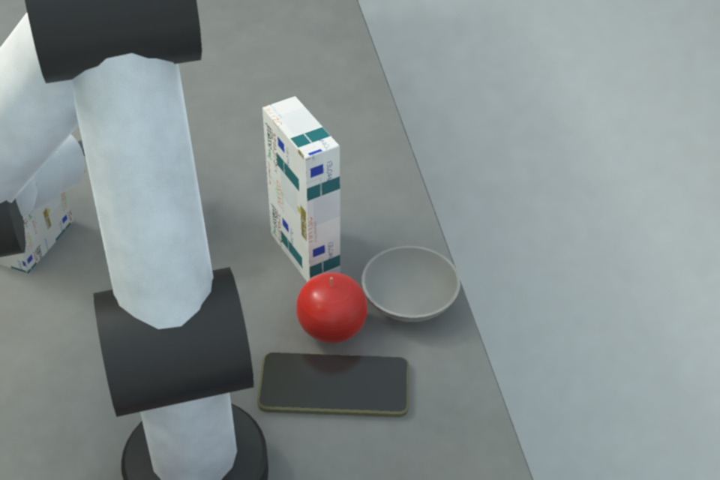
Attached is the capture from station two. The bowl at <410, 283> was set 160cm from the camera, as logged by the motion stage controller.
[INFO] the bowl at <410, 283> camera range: 160cm
